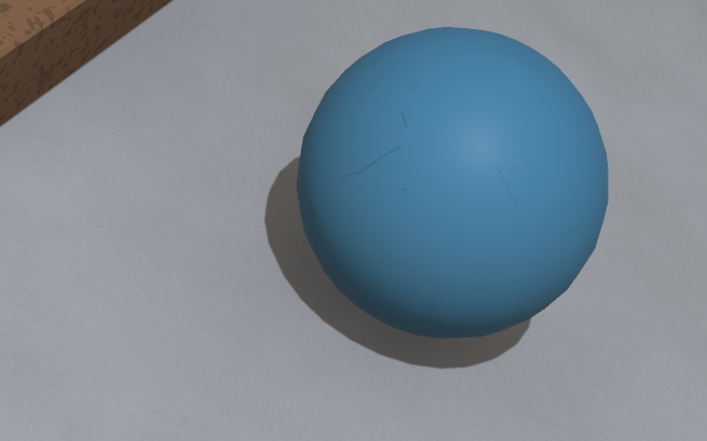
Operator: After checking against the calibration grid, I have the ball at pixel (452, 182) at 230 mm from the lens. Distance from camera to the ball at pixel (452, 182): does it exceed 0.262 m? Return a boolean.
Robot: False
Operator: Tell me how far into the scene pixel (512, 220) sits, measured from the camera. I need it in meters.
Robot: 0.232 m.
